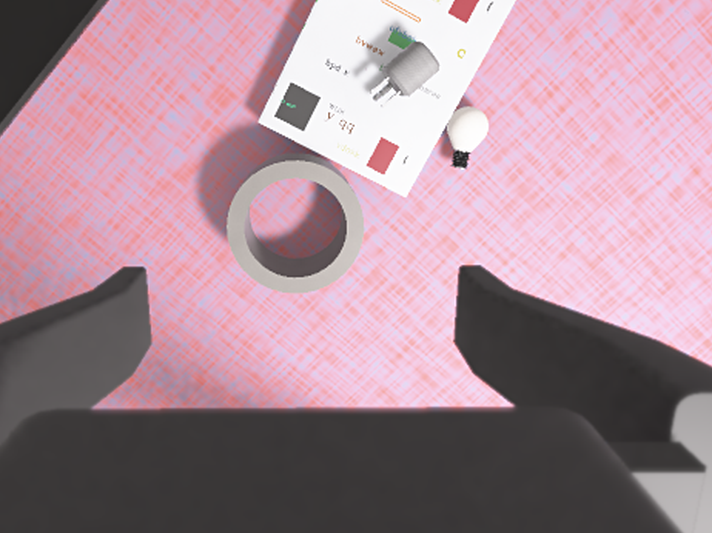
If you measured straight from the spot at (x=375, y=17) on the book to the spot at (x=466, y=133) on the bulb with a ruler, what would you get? 4.2 in
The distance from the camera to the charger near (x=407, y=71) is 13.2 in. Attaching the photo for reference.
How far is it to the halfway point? 6.6 in
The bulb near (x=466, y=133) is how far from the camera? 14.8 in
